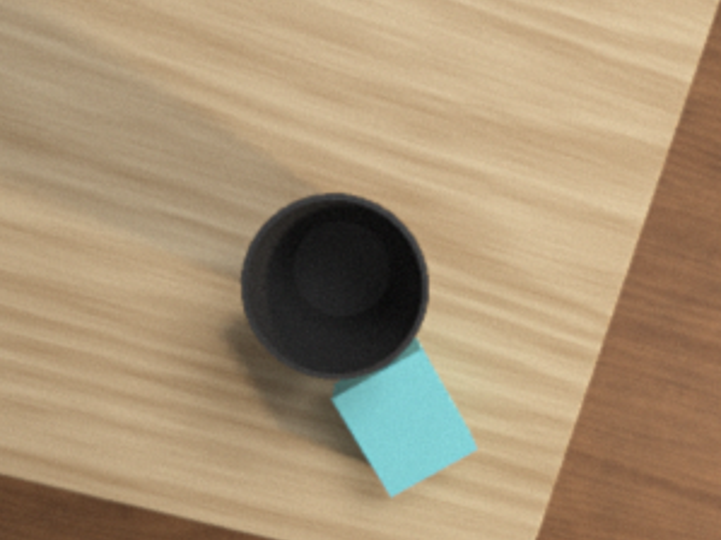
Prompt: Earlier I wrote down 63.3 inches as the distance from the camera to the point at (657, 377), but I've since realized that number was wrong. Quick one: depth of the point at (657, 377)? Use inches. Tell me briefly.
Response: Approximately 51.4 inches.

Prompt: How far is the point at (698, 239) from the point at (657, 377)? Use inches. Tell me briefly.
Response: About 9.2 inches apart.

